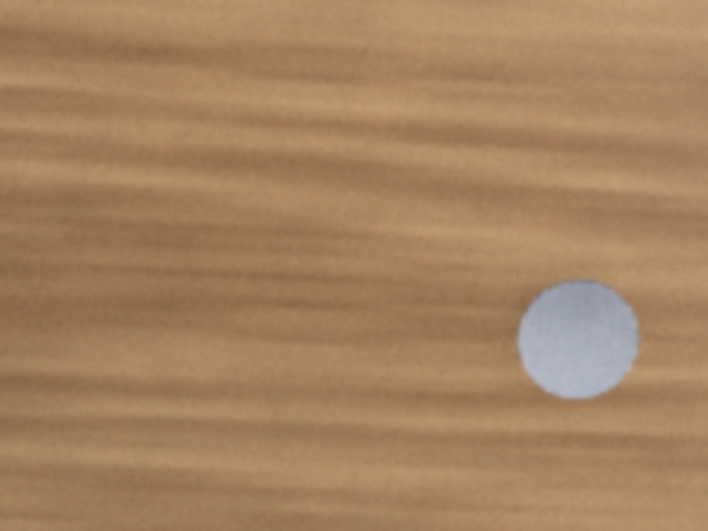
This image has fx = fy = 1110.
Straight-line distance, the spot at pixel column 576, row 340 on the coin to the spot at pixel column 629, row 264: 0.7 in.
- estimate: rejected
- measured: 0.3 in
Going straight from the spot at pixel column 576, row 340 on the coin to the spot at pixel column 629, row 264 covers 0.3 in.
